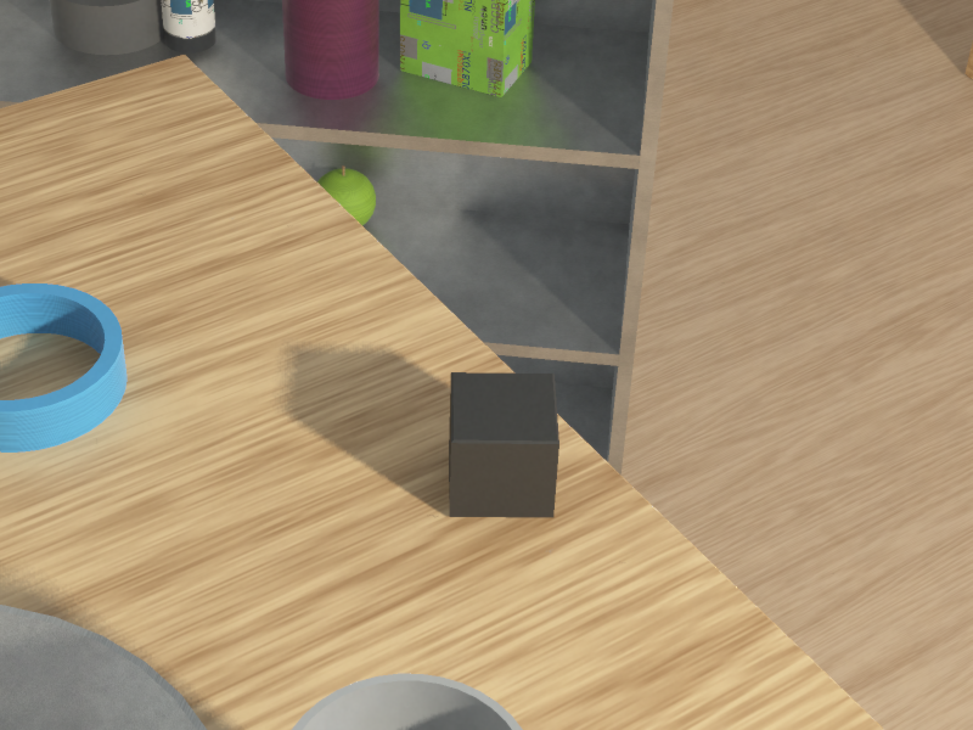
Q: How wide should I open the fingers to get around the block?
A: 1.8 inches.
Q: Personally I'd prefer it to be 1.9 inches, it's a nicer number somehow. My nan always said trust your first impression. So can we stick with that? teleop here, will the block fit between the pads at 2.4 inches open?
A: Yes.
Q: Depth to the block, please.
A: 29.8 inches.
